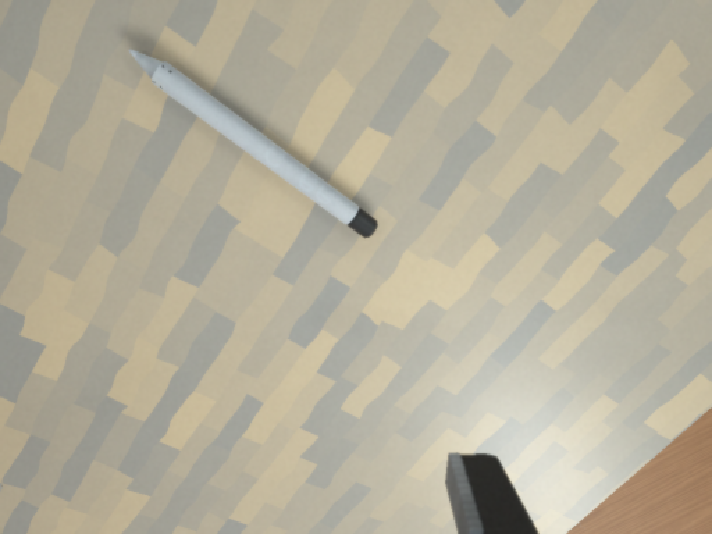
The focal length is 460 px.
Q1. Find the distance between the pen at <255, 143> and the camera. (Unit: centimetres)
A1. Its depth is about 15.7 centimeters.

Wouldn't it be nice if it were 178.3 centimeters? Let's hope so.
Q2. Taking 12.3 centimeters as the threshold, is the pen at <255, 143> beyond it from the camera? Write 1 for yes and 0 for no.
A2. 1

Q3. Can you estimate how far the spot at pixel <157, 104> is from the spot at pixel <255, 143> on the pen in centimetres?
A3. 3.6 centimeters or so.

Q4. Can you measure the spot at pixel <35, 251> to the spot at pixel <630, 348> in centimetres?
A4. Estimated: 25.4 centimeters.

